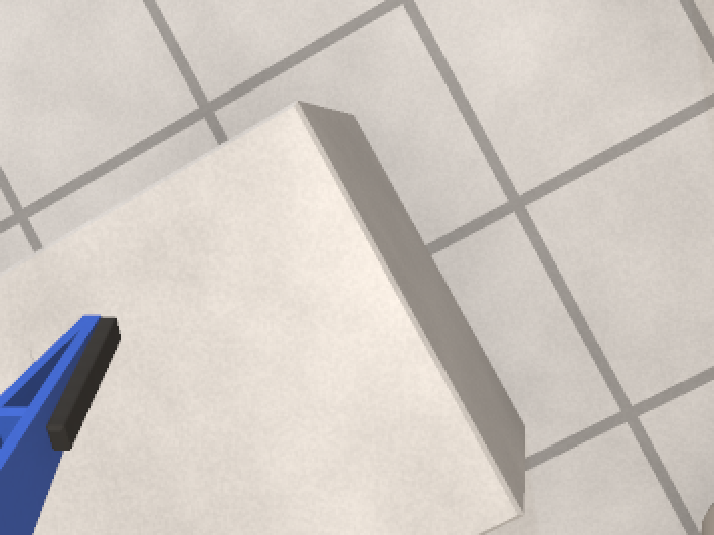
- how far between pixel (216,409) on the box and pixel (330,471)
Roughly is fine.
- around 2 cm
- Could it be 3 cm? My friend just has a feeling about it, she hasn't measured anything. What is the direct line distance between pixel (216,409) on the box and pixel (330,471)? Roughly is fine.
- around 2 cm
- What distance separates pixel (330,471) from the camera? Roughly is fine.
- around 15 cm
